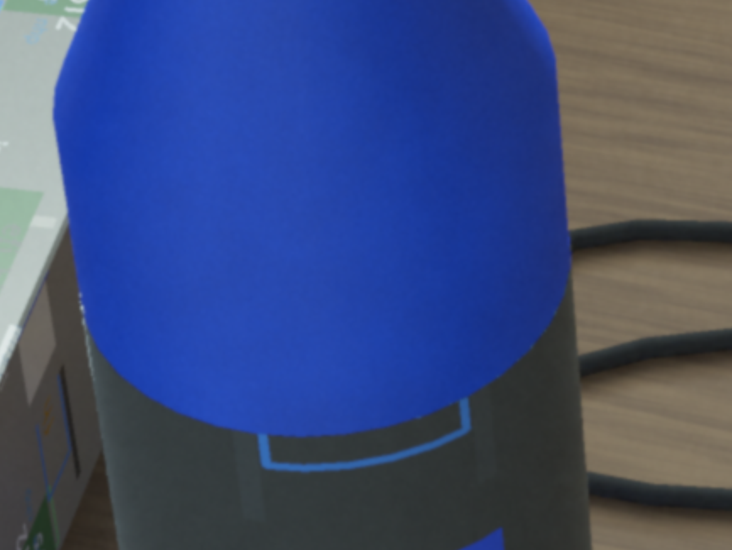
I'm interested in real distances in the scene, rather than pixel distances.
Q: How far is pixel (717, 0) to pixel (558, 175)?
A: 30.5 cm
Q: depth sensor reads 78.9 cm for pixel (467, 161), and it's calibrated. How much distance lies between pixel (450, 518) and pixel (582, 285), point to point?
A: 23.1 cm
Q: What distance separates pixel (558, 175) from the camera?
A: 81.6 cm
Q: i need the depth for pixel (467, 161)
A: 78.9 cm
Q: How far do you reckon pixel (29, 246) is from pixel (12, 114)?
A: 3.8 cm
